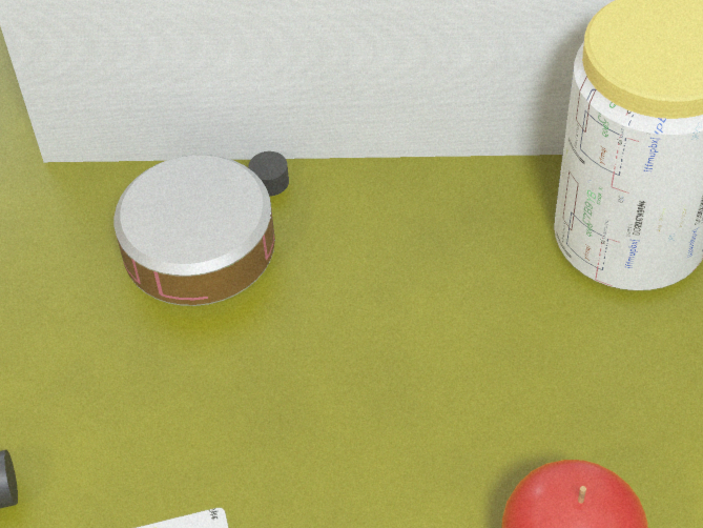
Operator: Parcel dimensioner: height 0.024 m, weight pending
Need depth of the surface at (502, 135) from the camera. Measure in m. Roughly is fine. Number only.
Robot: 0.76
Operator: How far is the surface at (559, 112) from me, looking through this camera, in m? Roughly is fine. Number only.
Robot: 0.74
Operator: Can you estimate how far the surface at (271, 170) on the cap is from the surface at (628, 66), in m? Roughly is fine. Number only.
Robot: 0.23
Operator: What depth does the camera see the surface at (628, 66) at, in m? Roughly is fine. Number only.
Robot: 0.61
